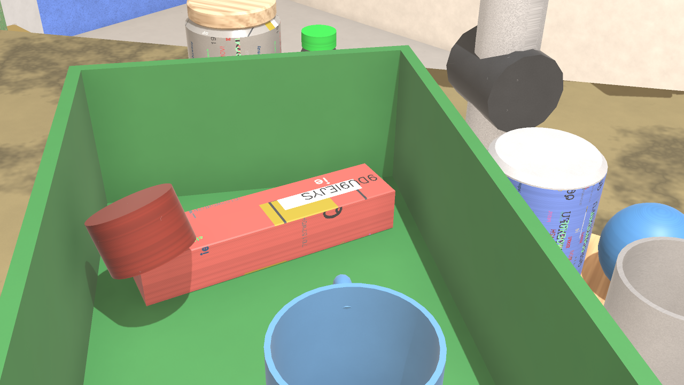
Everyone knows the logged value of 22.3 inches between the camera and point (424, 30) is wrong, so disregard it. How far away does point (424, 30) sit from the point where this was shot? 134.8 inches
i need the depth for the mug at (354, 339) 15.1 inches
